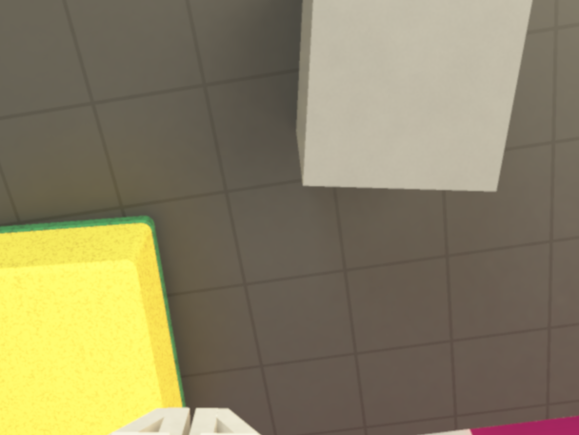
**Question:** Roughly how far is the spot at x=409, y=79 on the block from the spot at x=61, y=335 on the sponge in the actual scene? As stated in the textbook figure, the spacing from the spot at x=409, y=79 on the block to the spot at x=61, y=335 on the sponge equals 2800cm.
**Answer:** About 14.7cm, going by the photo. Is 2800cm a typo?

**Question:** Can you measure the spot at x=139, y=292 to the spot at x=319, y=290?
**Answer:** 7.9cm.

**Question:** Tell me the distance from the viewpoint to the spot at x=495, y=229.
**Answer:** 26.1cm.

